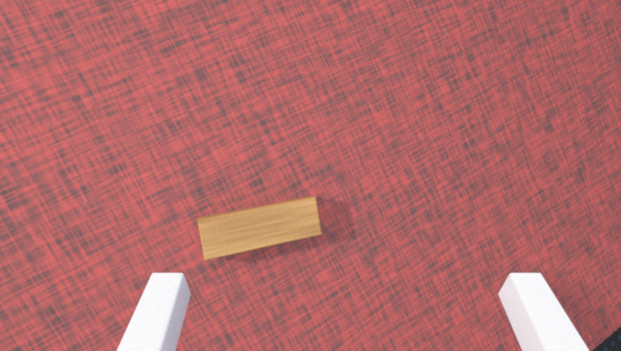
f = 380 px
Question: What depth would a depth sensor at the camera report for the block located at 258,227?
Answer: 21.2 cm.

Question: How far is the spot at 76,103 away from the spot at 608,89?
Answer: 37.1 cm.

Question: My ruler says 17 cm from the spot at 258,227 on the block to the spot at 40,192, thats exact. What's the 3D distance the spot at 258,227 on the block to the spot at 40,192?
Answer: 17 cm.

